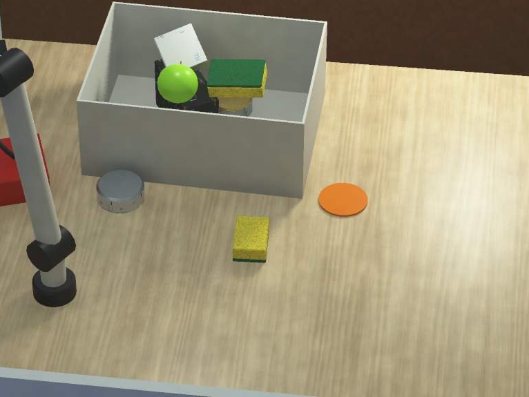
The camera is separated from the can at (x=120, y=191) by 11.6ft.
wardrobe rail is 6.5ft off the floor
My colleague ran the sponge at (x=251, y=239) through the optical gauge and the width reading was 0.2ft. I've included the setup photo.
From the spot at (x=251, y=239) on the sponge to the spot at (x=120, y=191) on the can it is 0.9ft.
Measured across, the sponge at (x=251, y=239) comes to 0.2ft.
